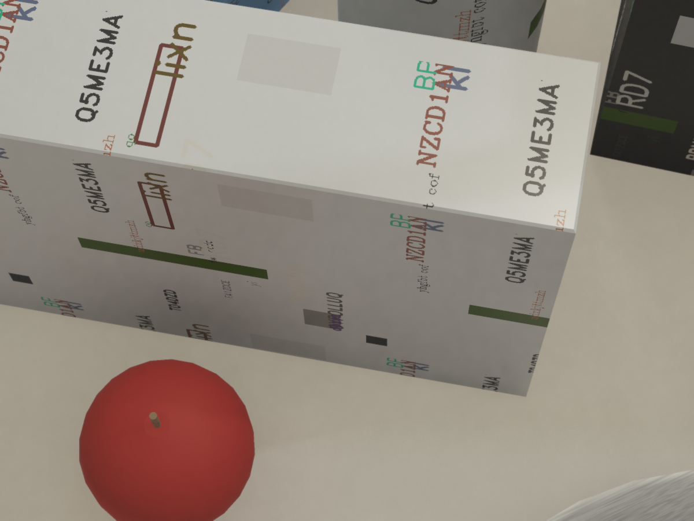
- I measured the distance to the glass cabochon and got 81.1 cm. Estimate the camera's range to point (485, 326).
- Around 51.7 cm
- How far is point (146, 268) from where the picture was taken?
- Around 52.7 cm
